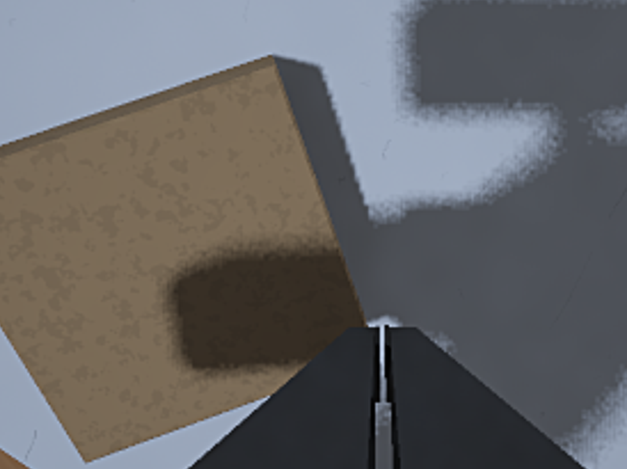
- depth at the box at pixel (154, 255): 15.5 centimeters.
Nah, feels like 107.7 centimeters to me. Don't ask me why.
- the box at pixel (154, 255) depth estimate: 15.5 centimeters.
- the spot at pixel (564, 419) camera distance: 22.7 centimeters.
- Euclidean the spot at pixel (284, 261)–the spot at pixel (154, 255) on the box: 3.1 centimeters.
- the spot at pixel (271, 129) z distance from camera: 14.8 centimeters.
